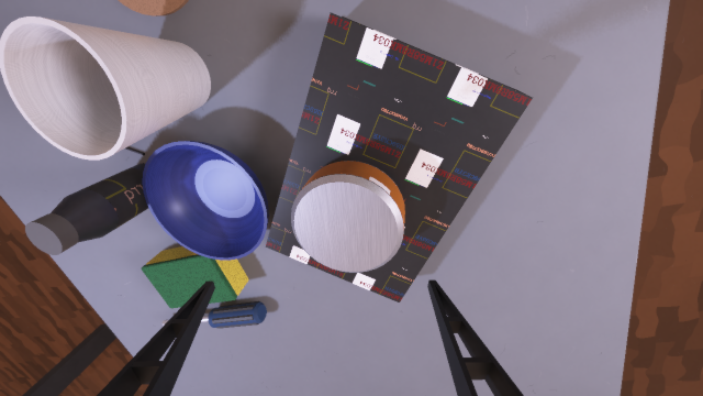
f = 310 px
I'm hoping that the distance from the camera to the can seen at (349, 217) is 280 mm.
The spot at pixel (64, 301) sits 1618 mm from the camera.
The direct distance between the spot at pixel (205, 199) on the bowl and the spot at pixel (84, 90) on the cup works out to 133 mm.
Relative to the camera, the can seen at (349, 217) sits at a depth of 216 mm.
